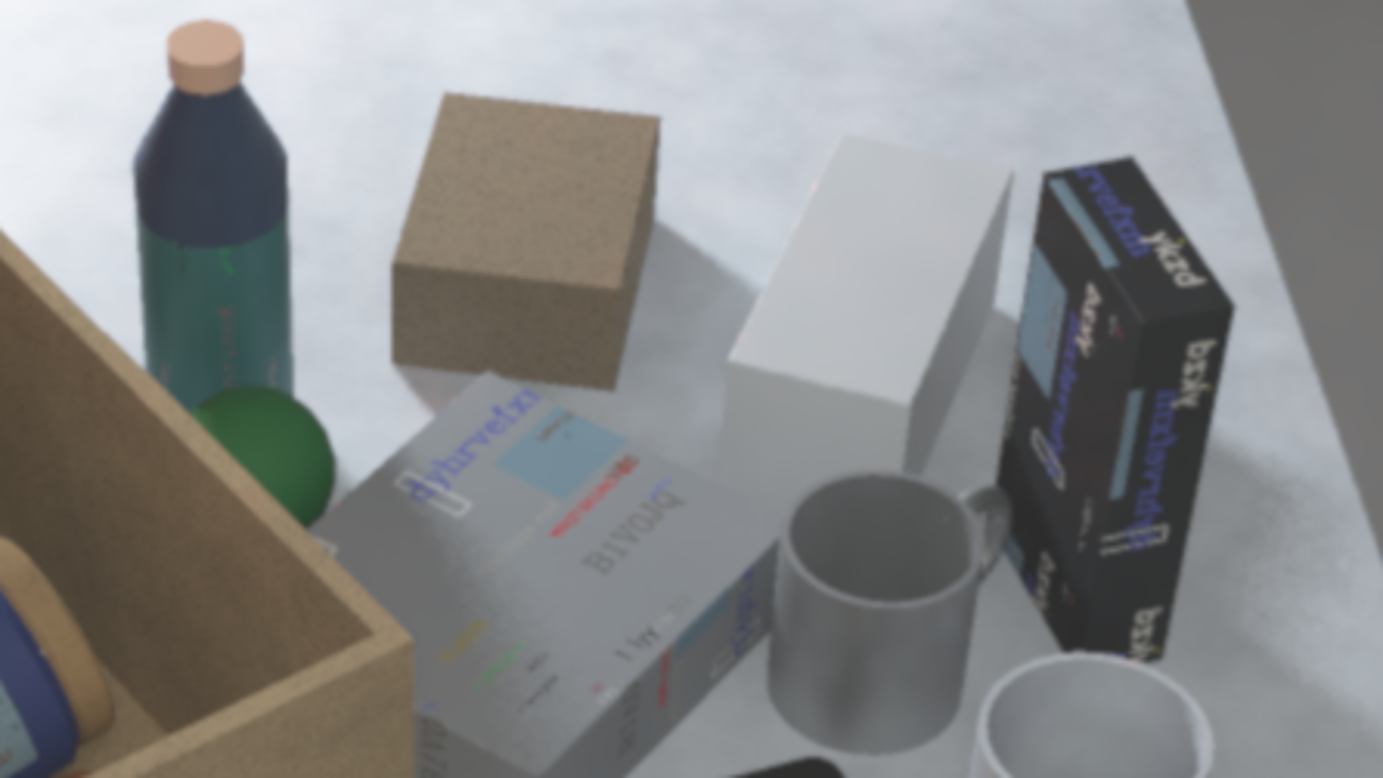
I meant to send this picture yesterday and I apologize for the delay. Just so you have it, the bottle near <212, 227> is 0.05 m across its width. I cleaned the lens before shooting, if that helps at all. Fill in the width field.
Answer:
0.05 m.
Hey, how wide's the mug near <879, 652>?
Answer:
Around 0.06 m.
